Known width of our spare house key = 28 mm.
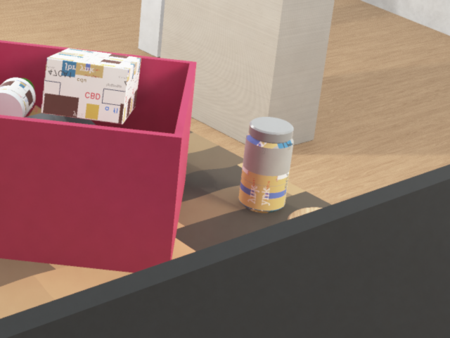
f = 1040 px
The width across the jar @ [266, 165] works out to 59 mm.
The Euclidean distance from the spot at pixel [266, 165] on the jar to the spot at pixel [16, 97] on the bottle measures 323 mm.
